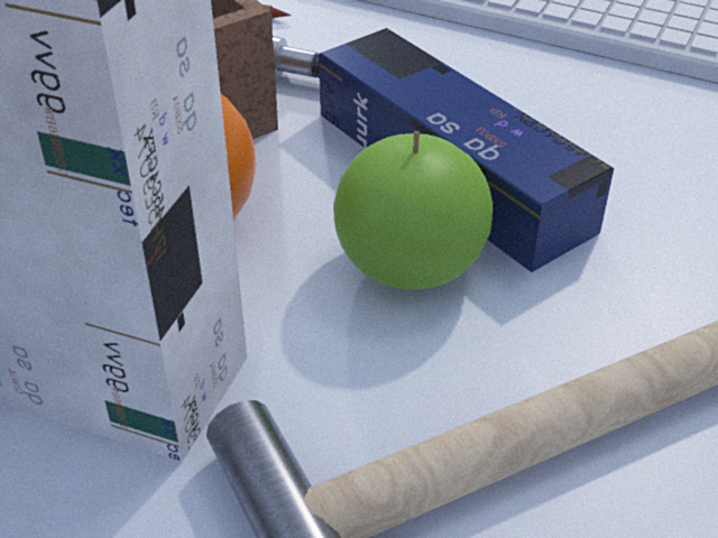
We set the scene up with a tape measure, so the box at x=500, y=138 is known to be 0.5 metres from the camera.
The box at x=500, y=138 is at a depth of 0.5 metres.
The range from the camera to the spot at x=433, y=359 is 0.446 metres.
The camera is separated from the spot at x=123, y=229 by 0.324 metres.
